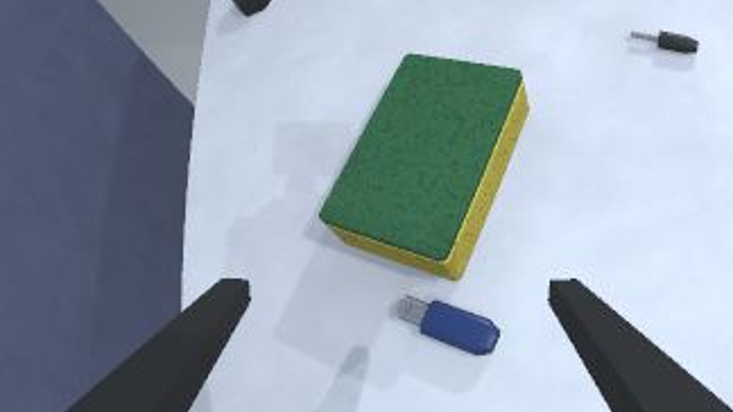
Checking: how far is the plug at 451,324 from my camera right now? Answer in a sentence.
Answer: In camera coordinates, the plug at 451,324 has a depth of 250 millimetres.
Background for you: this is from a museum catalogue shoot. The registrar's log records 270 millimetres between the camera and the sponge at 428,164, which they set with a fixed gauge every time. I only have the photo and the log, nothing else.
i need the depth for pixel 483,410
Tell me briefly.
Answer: The camera depth at pixel 483,410 is 239 millimetres.
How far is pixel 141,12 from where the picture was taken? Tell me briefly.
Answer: The distance between the lens and pixel 141,12 is 2363 millimetres.
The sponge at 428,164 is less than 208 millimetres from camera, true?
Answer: no
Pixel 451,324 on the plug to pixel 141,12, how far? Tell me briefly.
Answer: Straight-line distance, pixel 451,324 on the plug to pixel 141,12: 2586 millimetres.
